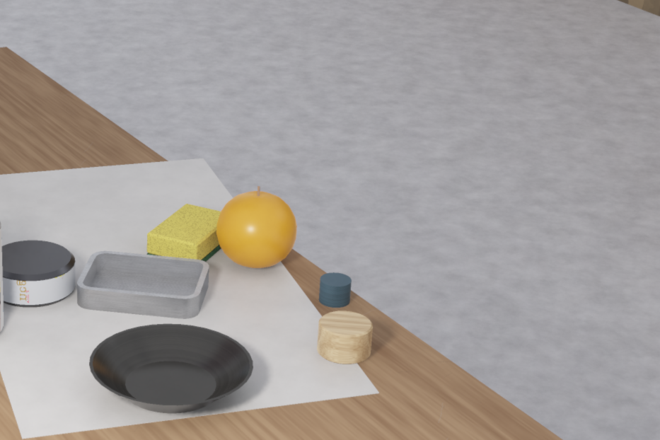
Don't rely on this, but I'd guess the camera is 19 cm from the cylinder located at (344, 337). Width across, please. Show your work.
Distance ~ 138.7 cm
Endpoints: (317, 335), (371, 339)
Apparent size = sqrt((371 - 317)**2 + (339 - 335)**2) = 54 px
Focal length ~ 1540 px
True size = distance * apparent size / focal length = 138.7 * 54 / 1540 = 4.9 cm
